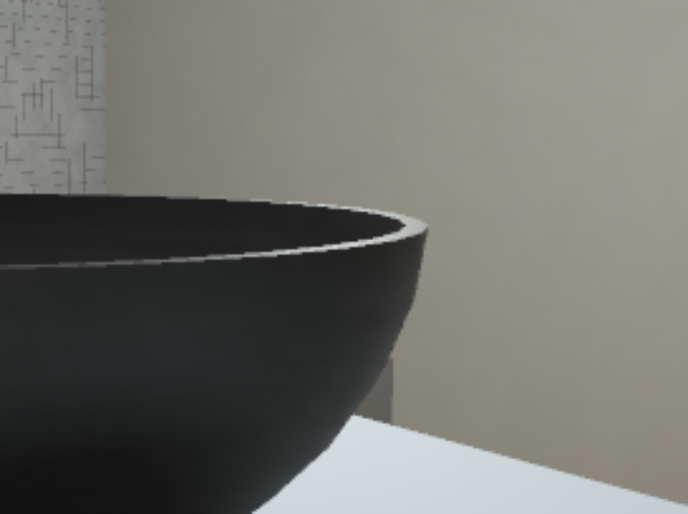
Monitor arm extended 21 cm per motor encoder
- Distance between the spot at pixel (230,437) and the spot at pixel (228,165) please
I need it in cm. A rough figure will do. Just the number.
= 358
